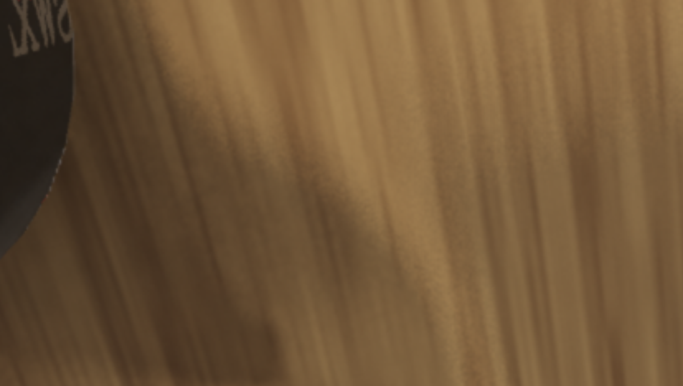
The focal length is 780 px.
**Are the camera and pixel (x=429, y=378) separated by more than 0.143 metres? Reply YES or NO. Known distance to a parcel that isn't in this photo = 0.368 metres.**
NO

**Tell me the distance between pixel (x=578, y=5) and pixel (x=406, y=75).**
0.025 metres

